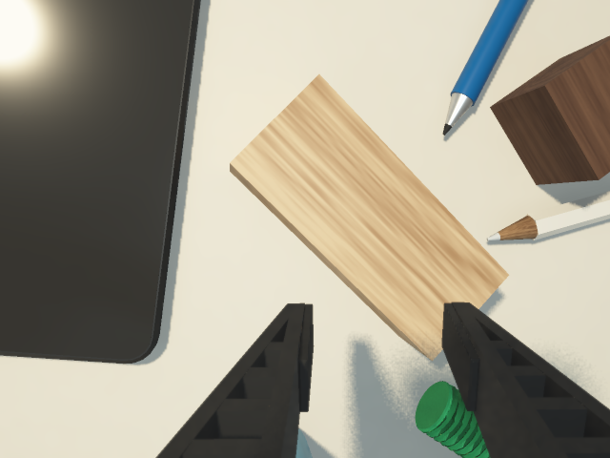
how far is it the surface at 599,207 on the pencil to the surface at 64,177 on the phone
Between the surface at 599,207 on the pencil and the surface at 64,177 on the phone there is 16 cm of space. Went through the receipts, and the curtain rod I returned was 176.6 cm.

16 cm.

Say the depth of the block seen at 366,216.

Approximately 13.3 cm.

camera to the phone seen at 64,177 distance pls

Approximately 14.3 cm.

